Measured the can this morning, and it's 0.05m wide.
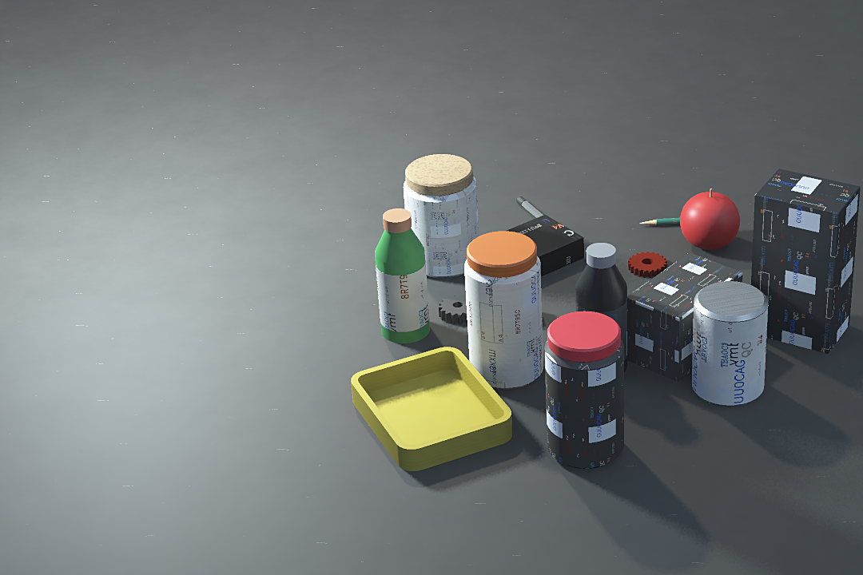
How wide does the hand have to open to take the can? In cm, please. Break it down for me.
Real span = 5.0 cm, as given
So the width is 5.0 cm.
